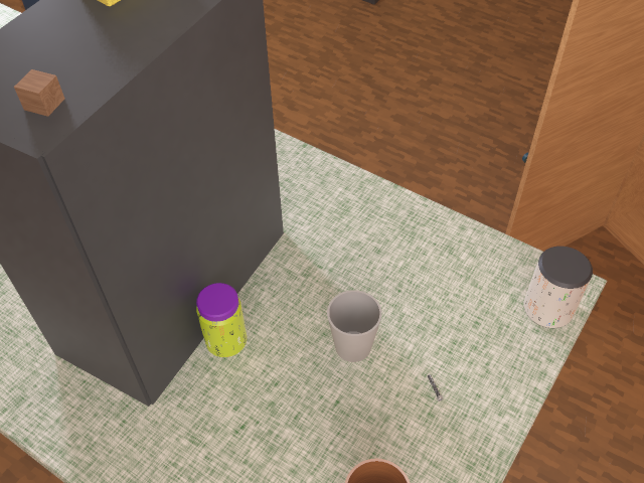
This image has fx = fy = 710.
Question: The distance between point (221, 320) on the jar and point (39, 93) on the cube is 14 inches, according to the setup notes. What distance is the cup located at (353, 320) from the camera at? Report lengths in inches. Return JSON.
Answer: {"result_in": 34.7}

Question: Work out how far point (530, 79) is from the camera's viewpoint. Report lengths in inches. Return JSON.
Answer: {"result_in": 86.9}

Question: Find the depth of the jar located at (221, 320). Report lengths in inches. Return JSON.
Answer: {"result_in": 32.1}

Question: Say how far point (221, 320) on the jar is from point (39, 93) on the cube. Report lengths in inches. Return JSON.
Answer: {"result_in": 14}

